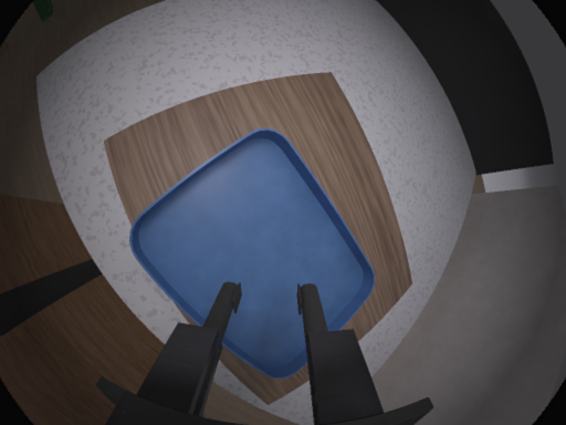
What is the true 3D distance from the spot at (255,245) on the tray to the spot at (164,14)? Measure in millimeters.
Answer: 431 mm
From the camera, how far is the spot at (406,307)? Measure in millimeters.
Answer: 366 mm
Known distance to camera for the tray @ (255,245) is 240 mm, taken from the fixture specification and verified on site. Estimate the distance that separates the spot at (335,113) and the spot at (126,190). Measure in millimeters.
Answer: 321 mm
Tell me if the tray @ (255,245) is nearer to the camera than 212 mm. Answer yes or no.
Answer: No
